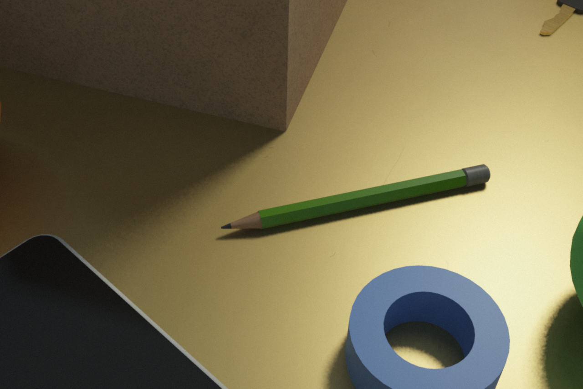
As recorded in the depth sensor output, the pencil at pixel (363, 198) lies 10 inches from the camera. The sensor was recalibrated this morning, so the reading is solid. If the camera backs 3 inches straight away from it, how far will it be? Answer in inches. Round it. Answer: 13
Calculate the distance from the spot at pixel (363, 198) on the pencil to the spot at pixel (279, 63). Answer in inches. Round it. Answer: 2
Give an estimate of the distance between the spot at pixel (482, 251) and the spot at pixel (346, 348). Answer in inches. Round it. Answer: 2
